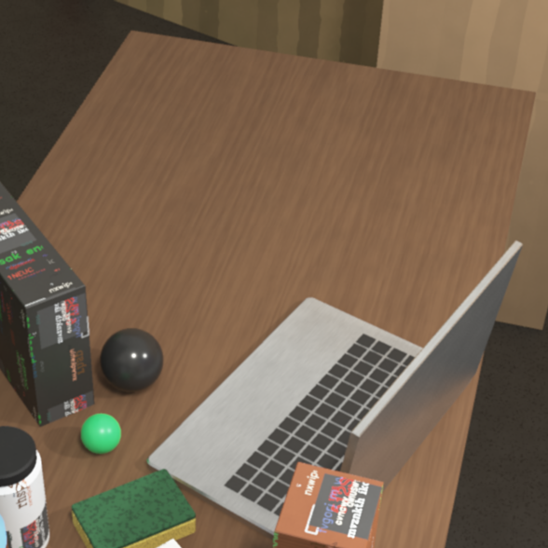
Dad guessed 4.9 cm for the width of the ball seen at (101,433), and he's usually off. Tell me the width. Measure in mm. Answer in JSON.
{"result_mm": 38}

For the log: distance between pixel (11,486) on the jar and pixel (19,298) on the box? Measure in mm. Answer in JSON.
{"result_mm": 192}

